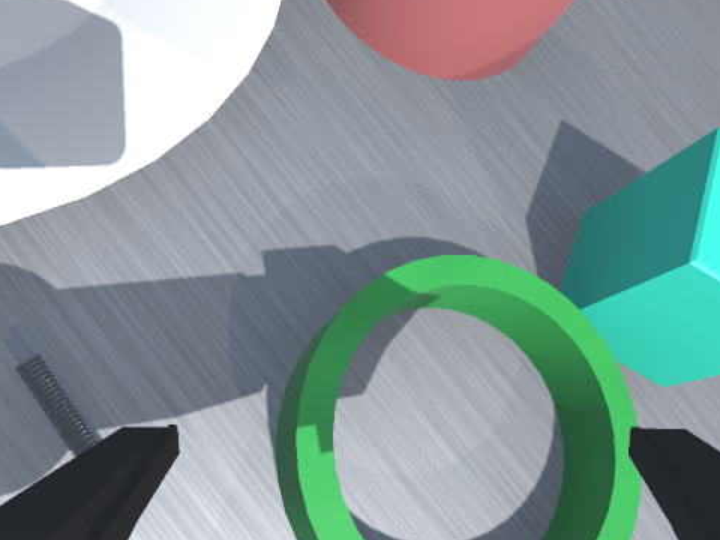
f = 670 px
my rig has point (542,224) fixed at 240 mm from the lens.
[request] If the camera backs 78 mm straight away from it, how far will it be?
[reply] 318 mm
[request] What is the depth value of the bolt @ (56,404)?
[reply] 171 mm
